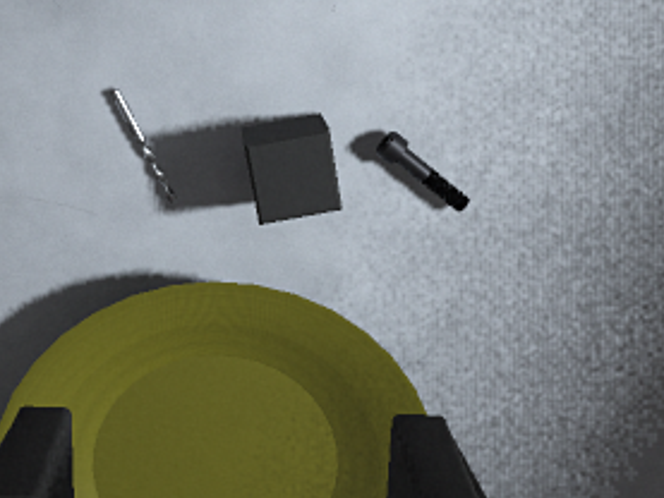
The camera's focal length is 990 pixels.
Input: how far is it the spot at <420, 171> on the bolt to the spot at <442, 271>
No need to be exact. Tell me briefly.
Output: 0.05 m
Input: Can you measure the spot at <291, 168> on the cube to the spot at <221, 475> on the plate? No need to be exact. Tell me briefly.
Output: ~0.16 m
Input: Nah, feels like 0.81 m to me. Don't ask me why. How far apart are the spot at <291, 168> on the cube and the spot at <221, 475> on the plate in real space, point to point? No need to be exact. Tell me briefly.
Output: 0.16 m or so.
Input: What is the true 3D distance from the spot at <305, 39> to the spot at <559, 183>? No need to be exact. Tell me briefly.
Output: Straight line: 0.13 m.
